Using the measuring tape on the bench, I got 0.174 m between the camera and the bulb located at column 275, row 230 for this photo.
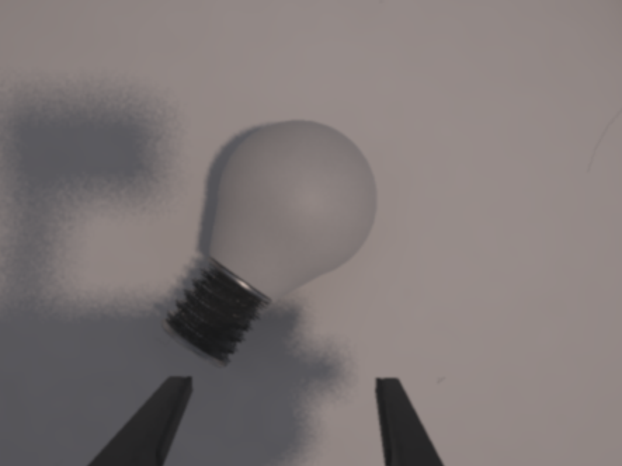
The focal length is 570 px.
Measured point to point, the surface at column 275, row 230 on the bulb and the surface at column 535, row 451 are 0.15 m apart.
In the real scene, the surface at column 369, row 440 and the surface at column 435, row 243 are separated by 0.082 m, point to point.
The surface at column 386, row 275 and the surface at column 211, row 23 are 0.121 m apart.
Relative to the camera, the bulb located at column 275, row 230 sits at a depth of 0.174 m.
